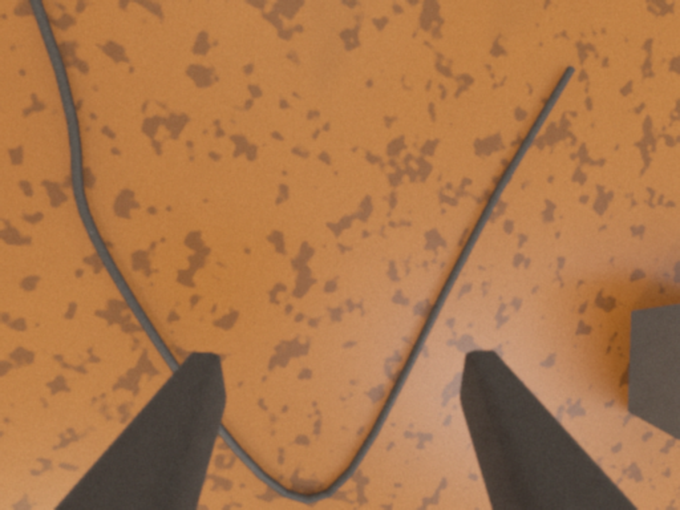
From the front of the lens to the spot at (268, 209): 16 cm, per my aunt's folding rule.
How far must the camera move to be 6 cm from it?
10 cm

